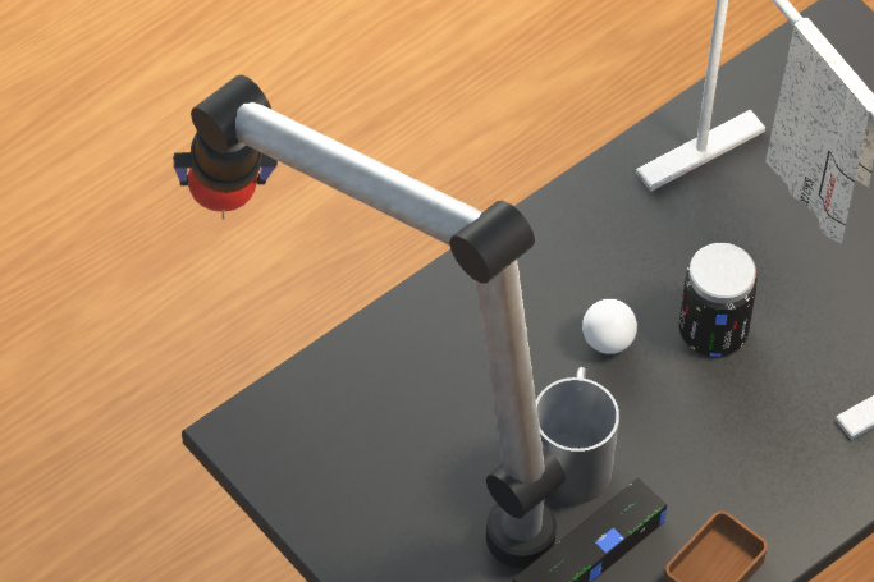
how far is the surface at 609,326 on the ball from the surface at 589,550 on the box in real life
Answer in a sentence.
I'd say 0.27 m.
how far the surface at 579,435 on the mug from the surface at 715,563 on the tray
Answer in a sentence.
That's roughly 0.21 m.
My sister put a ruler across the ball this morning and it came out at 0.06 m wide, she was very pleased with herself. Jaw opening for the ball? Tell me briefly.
0.06 m, going by the figure you gave.
